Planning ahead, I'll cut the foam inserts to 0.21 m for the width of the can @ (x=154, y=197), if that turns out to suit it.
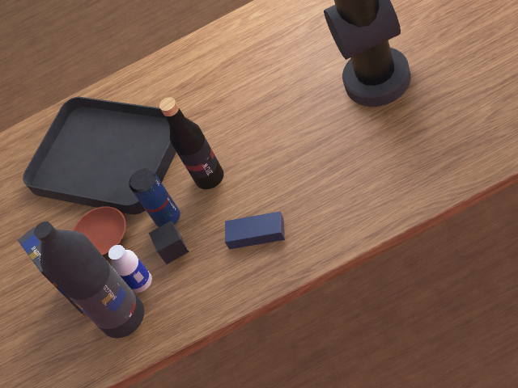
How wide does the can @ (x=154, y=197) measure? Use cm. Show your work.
Distance ≈ 167.8 cm
Edges: (143, 205), (166, 190)
Size in pixels = √((166 - 143)² + (205 - 190)²) = 27 px
Focal length ≈ 910 px
True size = distance · size in pixels / focal length = 167.8 · 27 / 910 = 5.0 cm
